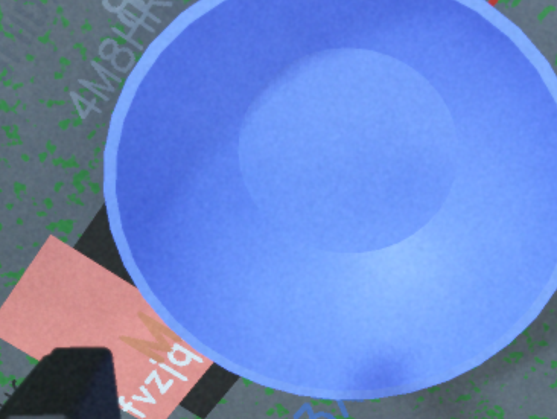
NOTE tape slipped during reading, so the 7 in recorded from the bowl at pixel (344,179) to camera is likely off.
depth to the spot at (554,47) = 8.1 in
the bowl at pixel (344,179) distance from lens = 8.8 in
